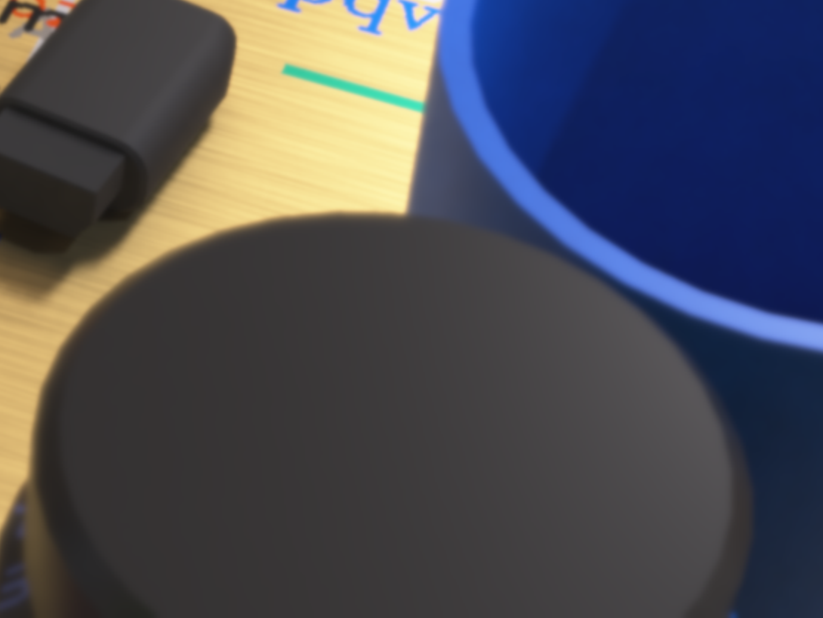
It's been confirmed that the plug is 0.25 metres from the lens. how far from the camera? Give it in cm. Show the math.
Distance from the camera ≈ 25.0 cm (your figure)
So the depth is 25.0 cm.
